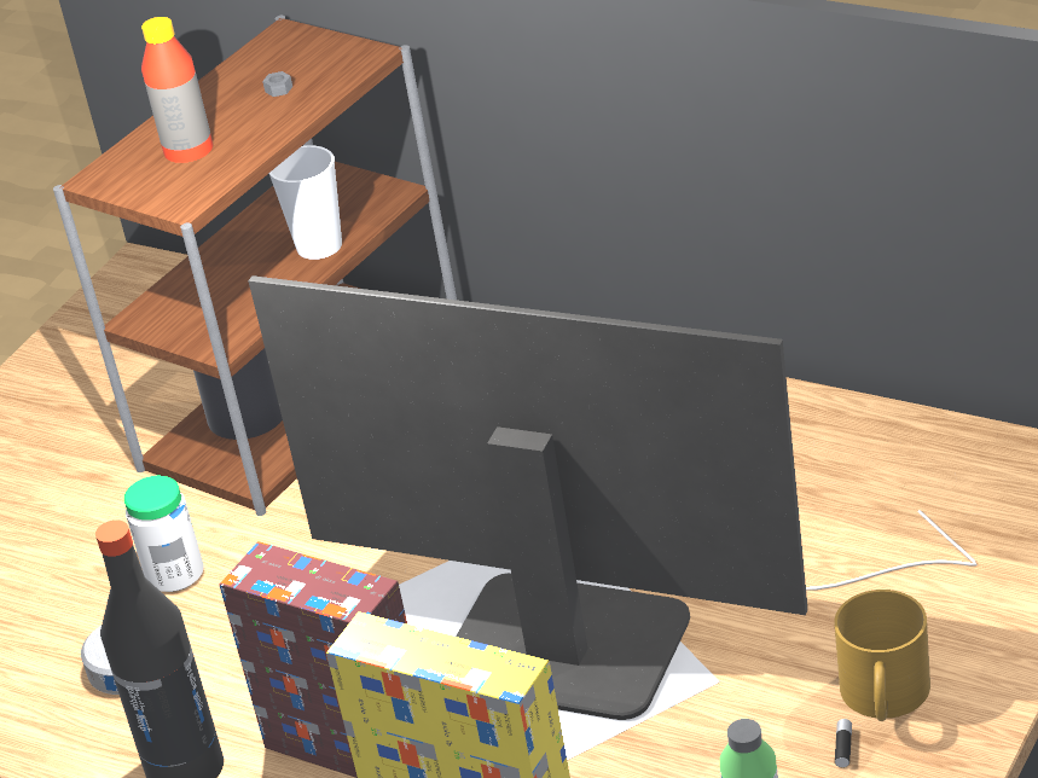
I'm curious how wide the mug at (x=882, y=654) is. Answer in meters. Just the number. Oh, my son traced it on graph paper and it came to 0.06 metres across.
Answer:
0.06
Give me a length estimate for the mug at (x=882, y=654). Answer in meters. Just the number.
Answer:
0.09
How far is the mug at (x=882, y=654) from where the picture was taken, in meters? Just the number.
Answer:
1.75
